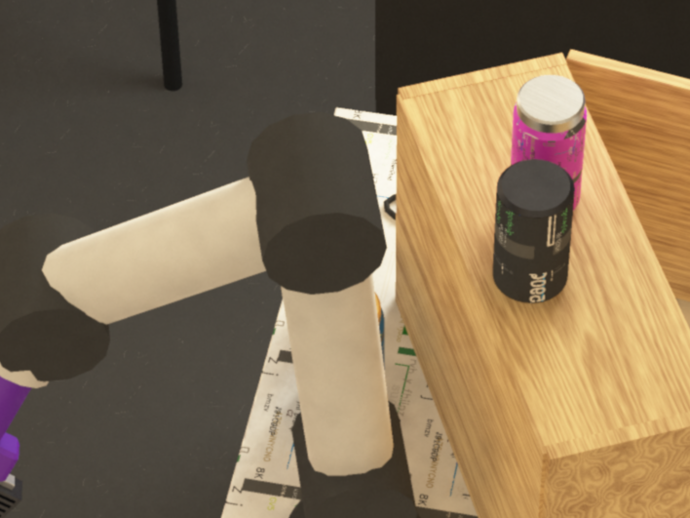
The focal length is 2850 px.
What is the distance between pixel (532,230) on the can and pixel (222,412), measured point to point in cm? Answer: 151 cm
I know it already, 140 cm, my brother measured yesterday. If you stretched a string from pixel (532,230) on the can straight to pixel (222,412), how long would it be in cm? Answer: 140 cm
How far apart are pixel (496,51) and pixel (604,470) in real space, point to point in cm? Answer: 93 cm
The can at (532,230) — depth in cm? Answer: 224 cm
